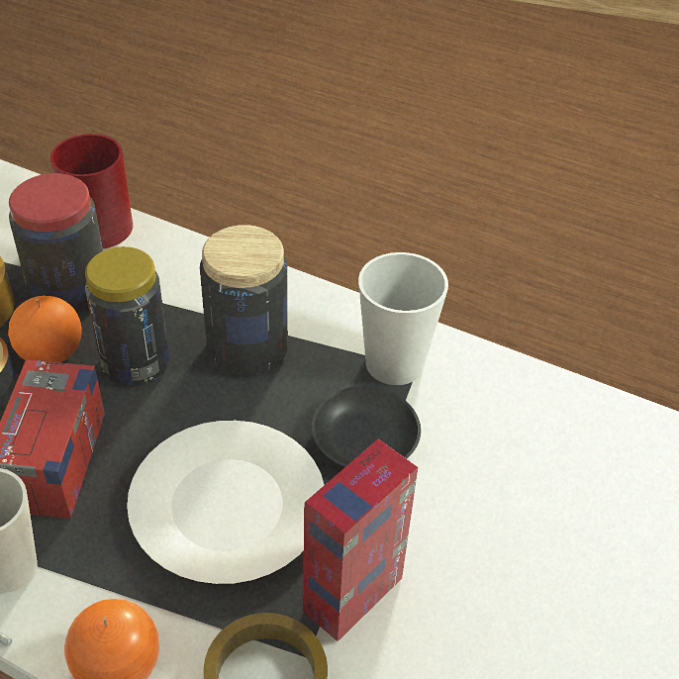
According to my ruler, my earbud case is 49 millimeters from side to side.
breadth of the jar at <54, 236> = 83 millimeters
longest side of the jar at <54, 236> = 136 millimeters
